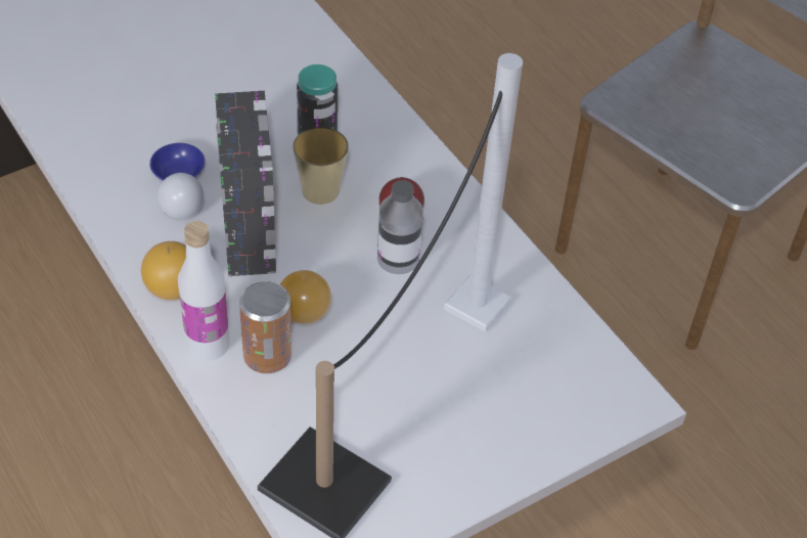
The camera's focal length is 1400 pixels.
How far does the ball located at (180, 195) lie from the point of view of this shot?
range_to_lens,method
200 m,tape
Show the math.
200 m can't be right, so I'll go by the picture.
Actual span: about 6.5 cm
Edges: (158, 195), (203, 195)
Span in the image = 203 - 158 = 45 px
Depth = focal length * actual span / span in the image = 1400 * 6.5 / 45 = 202.2 cm
